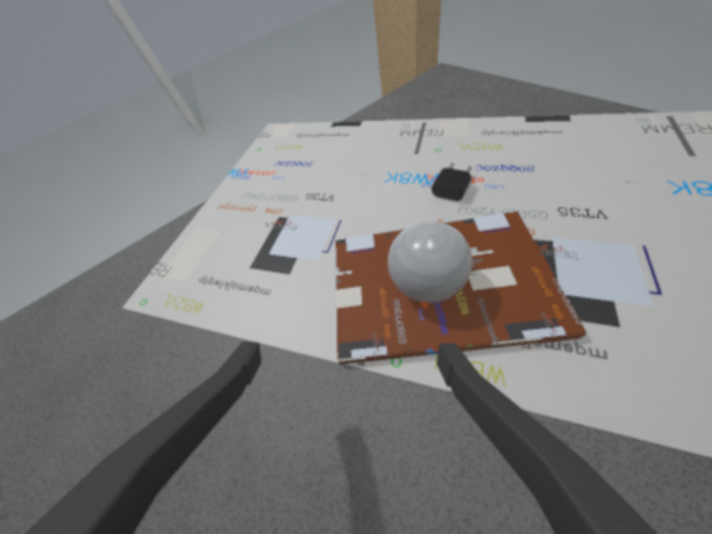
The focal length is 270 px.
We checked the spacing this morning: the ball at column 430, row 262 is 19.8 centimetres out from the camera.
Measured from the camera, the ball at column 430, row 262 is 19.8 centimetres away.
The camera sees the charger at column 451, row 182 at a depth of 31.5 centimetres.
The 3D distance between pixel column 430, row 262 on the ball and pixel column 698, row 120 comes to 42.9 centimetres.
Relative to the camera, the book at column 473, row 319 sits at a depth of 23.2 centimetres.
